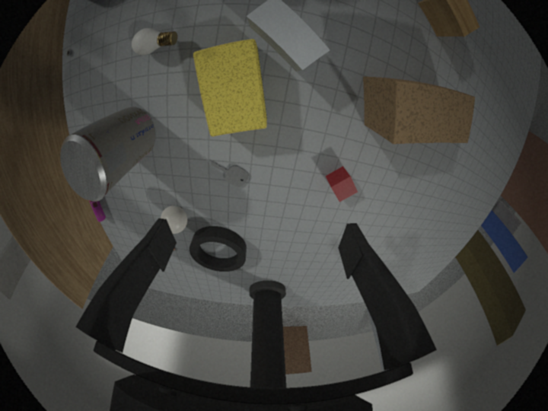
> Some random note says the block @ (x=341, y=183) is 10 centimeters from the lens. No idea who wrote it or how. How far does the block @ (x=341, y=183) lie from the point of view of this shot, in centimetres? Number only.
22.6
